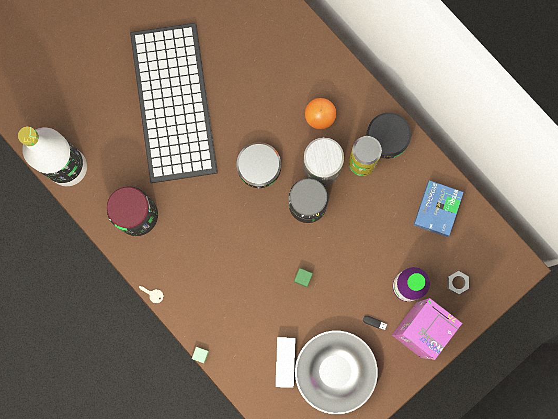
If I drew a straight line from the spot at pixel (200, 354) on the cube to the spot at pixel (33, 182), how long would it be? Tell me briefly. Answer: 0.94 m
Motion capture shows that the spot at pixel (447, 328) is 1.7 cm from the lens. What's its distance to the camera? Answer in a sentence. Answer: I think there's been a mix-up: it looks like 1.73 m, not 1.7 cm.
